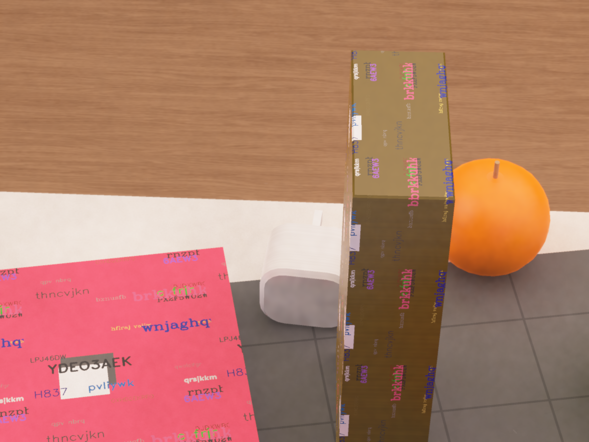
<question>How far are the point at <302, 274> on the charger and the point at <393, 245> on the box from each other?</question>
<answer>Roughly 0.17m</answer>
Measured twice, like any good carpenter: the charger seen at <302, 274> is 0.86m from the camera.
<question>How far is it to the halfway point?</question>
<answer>0.43m</answer>
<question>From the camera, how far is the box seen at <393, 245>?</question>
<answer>Roughly 0.694m</answer>
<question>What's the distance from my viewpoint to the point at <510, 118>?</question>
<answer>Roughly 2.324m</answer>
